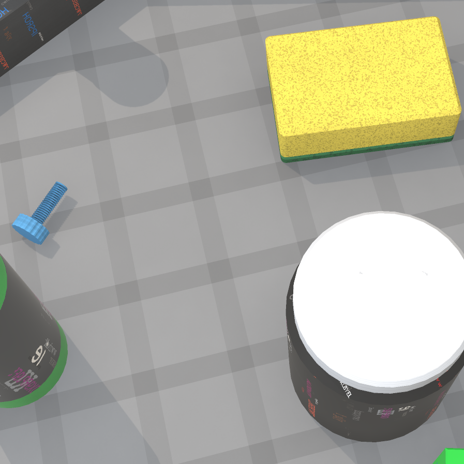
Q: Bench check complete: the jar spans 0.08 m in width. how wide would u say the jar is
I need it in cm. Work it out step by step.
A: Physical span = 8.0 cm, as given
Answer: 8.0 cm
